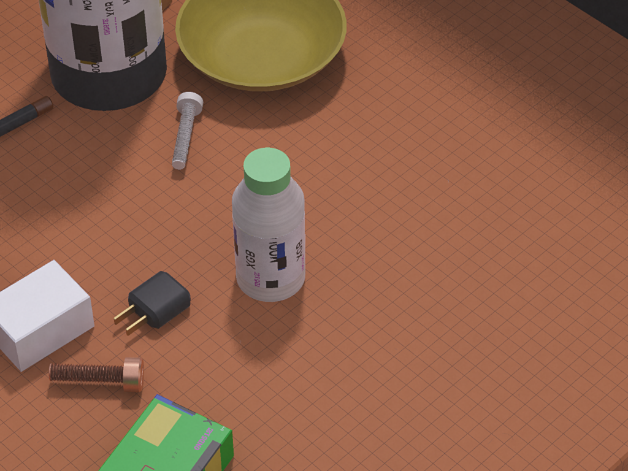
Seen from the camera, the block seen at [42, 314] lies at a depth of 126 cm.
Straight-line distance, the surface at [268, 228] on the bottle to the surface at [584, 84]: 32 cm.
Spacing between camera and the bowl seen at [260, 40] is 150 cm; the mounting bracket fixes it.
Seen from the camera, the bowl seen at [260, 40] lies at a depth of 150 cm.
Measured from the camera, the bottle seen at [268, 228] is 128 cm away.
